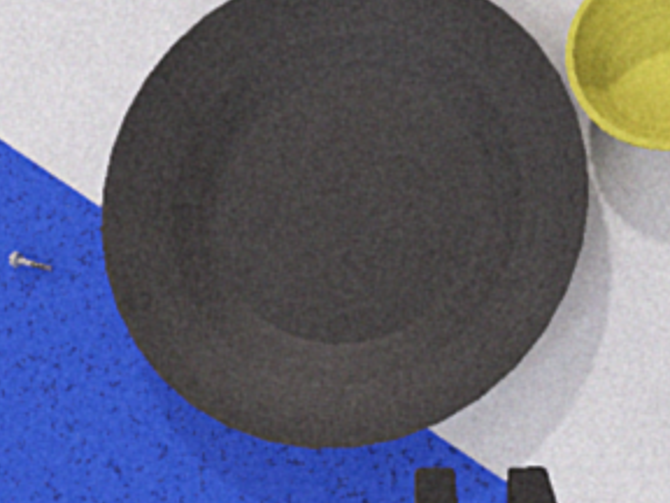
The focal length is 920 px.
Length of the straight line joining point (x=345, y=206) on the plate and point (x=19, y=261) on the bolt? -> 0.158 m
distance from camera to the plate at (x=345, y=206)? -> 0.409 m
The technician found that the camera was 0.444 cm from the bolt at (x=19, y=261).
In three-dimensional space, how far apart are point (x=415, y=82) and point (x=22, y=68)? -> 0.199 m
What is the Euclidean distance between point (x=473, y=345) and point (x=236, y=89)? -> 0.161 m
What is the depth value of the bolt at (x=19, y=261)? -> I think there's been a mix-up: it looks like 0.444 m, not 0.444 cm.
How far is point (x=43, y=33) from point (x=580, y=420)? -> 0.318 m
